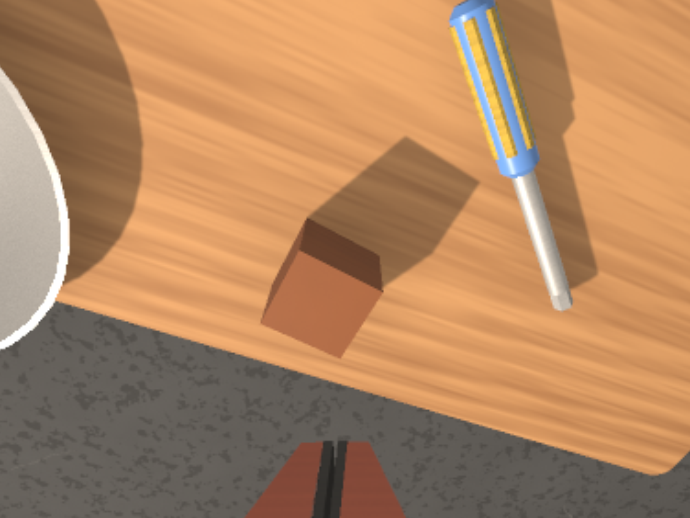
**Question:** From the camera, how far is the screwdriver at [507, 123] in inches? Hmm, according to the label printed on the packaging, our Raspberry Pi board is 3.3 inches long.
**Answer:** 7.7 inches

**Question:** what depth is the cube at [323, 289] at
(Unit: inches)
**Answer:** 7.9 inches

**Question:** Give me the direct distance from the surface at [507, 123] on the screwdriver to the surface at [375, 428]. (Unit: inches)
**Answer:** 6.9 inches

